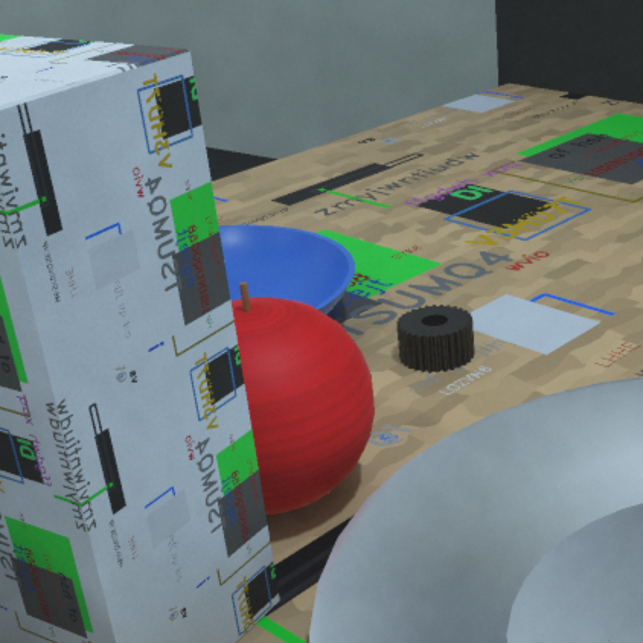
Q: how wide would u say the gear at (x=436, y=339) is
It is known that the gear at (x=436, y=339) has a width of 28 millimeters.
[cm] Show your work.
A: Actual size ≈ 2.8 cm (as stated)
No estimate is needed, so the answer is 2.8 cm.
